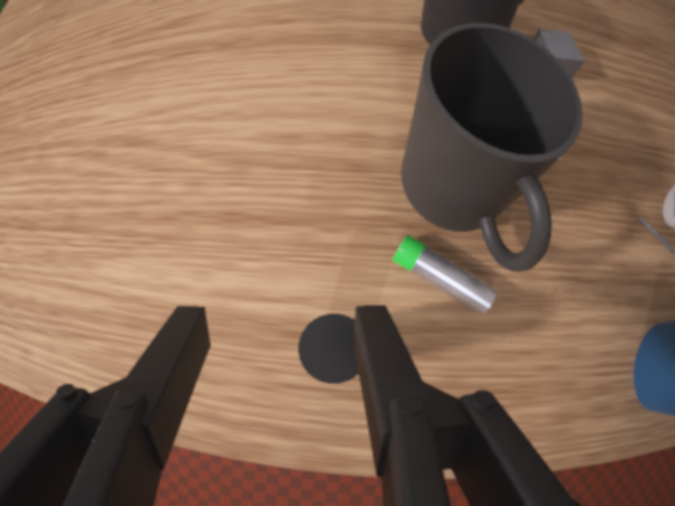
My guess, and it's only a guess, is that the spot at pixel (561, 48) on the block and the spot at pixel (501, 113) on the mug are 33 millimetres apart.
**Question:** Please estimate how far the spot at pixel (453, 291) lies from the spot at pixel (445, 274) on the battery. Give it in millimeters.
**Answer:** 12 millimetres

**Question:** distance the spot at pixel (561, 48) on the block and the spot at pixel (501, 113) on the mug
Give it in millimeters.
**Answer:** 108 millimetres

